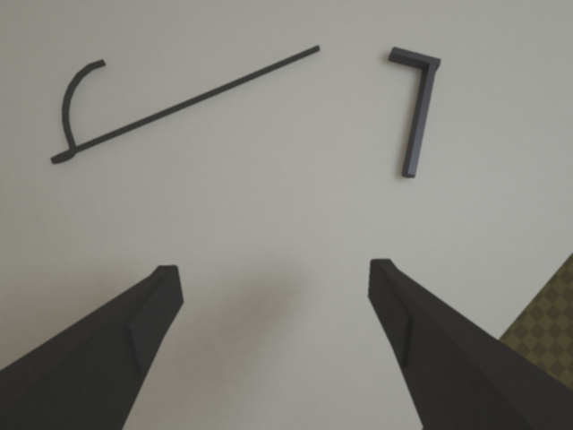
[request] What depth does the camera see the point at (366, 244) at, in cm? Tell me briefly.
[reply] Somewhere near 17.8 cm.
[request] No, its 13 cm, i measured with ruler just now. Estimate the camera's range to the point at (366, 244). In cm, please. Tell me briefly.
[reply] From what you told me, 13 cm.
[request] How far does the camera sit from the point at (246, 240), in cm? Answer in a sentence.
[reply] That's 12.7 cm.
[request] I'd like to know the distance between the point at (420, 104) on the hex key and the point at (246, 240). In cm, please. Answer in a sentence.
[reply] I get 10.4 cm.
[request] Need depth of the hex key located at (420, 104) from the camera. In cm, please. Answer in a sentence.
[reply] That's 13.2 cm.
